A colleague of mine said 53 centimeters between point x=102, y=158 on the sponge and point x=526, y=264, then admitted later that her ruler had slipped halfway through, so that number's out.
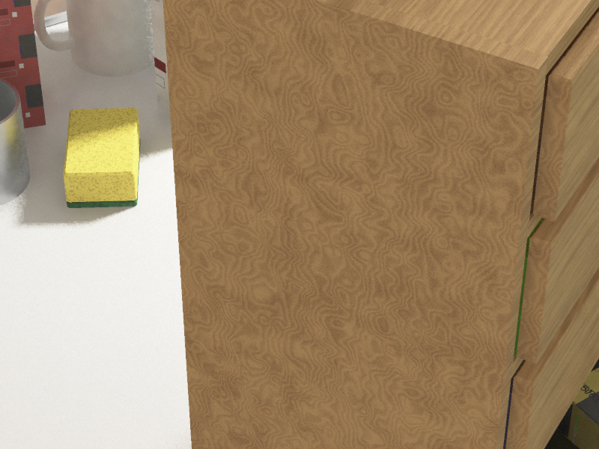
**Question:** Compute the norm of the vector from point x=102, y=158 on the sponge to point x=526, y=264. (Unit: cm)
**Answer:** 69.5 cm

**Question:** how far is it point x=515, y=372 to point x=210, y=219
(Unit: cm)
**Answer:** 19.4 cm

